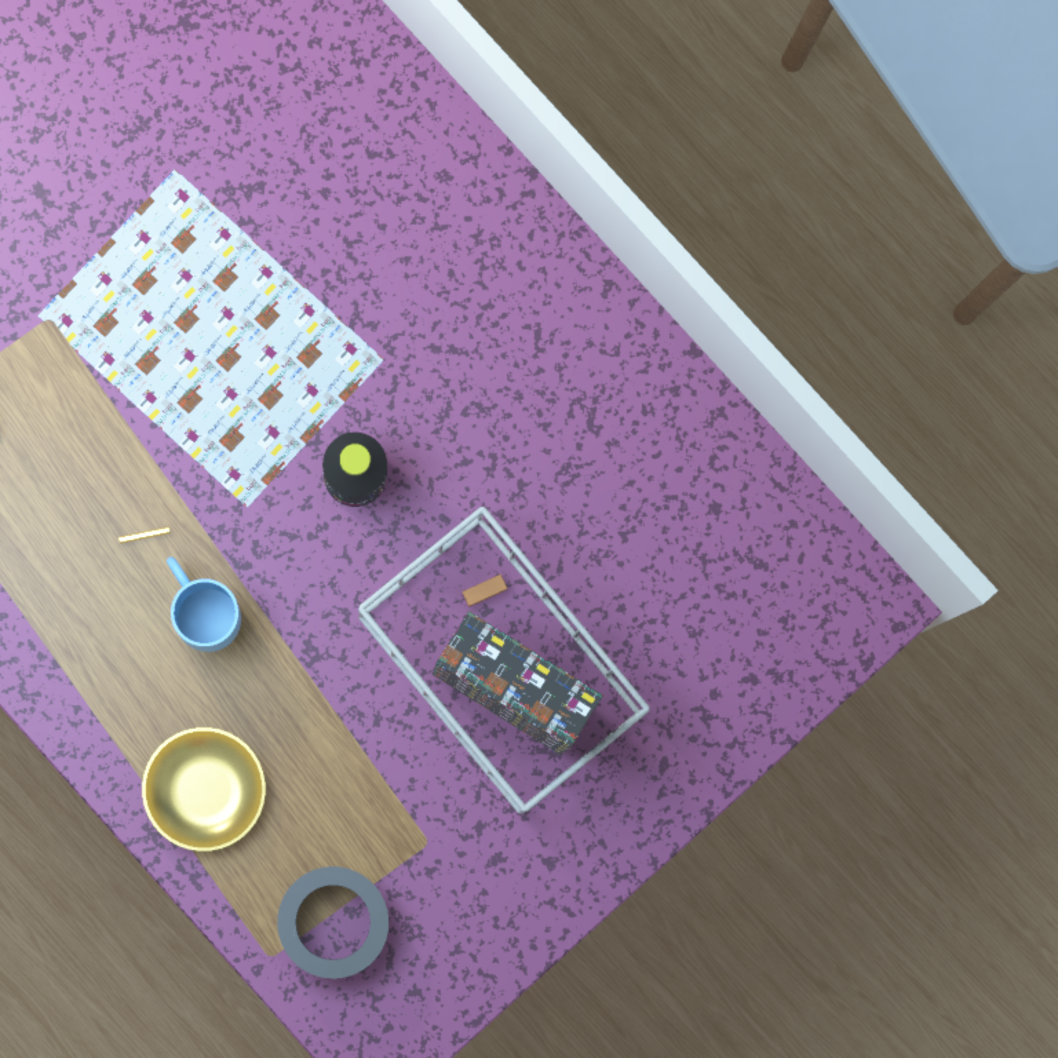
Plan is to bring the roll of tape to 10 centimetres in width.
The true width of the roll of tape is 11 centimetres.
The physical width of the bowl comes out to 12 centimetres.
